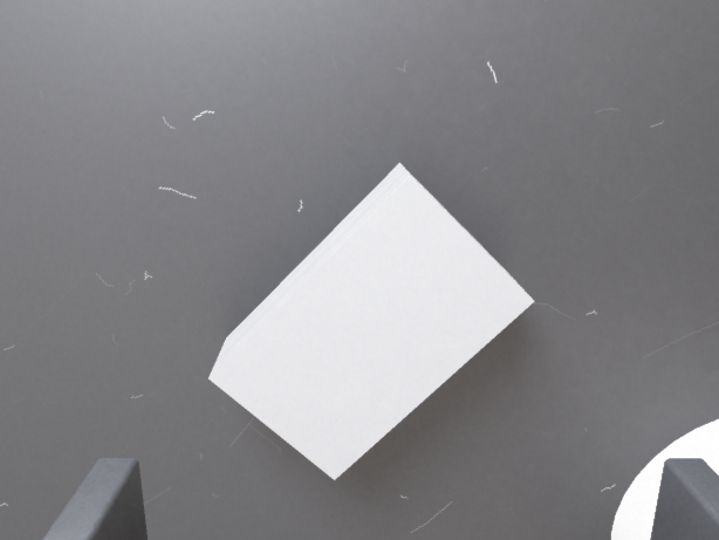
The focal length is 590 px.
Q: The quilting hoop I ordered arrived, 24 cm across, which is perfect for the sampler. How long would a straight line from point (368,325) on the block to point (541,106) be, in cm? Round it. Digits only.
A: 9
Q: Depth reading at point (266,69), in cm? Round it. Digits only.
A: 19
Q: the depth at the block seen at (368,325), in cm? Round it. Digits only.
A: 18
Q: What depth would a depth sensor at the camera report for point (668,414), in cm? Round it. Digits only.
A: 23
